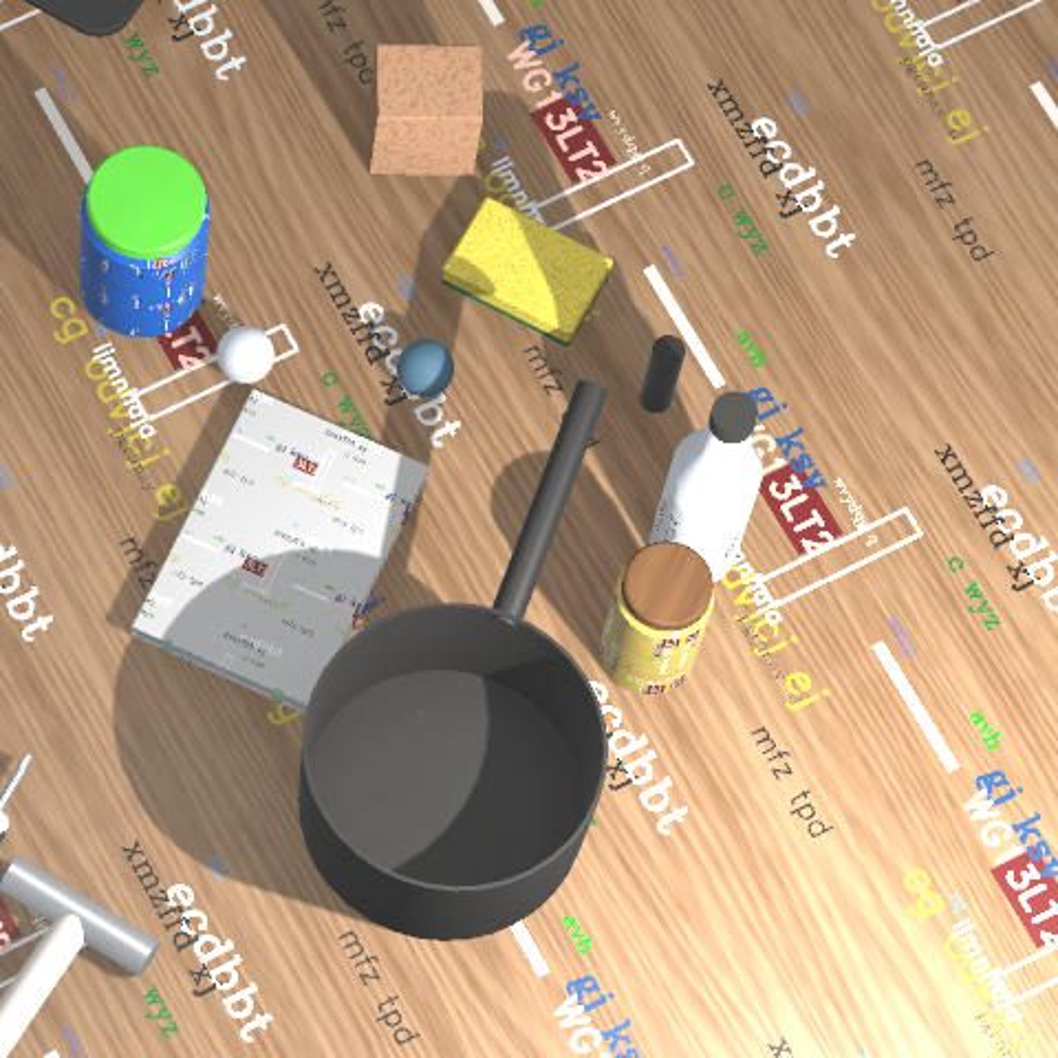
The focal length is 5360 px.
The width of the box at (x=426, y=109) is 0.08 meters.
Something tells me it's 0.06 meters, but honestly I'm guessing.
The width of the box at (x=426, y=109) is 0.08 meters.
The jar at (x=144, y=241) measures 0.08 meters across.
